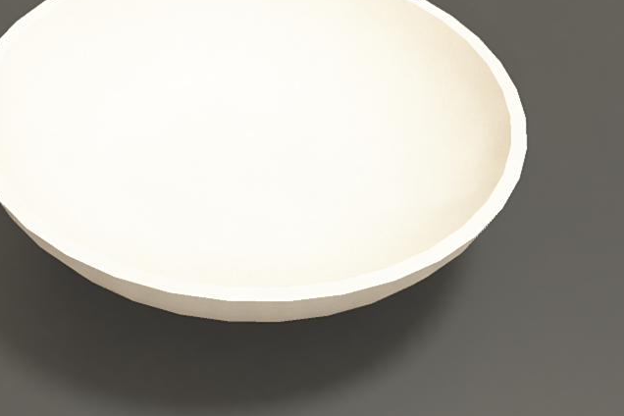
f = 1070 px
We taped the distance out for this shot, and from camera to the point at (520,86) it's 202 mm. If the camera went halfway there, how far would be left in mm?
101

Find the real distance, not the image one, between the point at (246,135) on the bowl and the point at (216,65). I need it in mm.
17

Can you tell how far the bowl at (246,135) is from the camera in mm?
181

